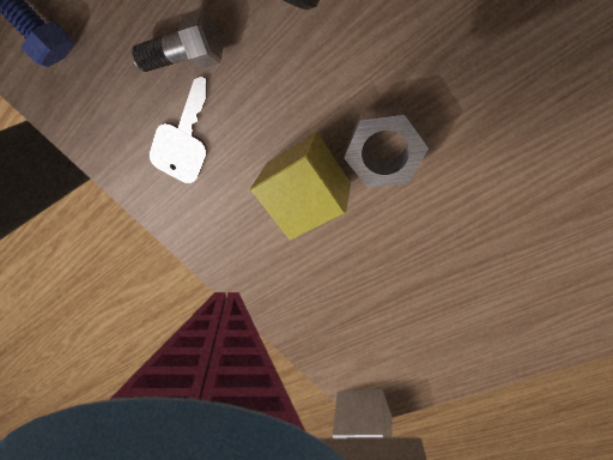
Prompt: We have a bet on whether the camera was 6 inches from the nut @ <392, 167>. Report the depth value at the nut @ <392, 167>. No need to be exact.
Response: 7 inches

